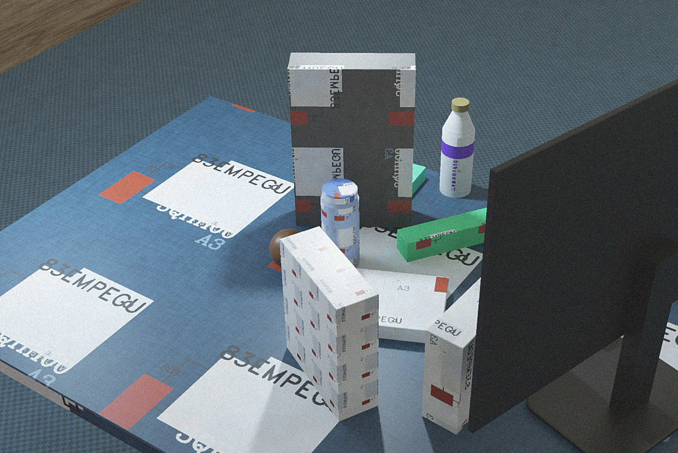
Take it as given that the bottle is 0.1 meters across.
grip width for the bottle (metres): 0.1
